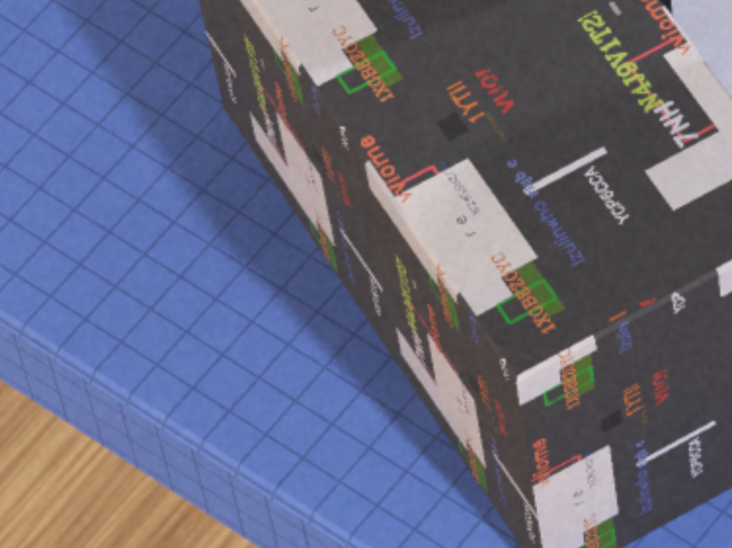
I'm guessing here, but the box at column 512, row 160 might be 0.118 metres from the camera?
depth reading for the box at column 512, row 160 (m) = 0.97
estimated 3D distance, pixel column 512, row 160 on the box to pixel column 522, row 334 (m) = 0.037
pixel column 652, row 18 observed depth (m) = 0.983
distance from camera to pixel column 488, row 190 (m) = 0.967
